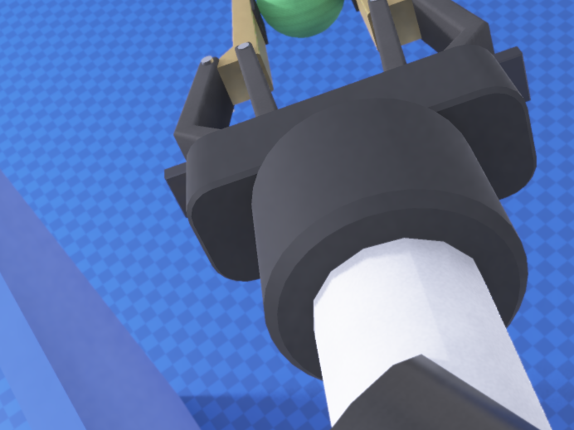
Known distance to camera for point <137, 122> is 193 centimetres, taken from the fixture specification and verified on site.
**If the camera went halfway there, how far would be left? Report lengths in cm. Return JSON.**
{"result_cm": 96.5}

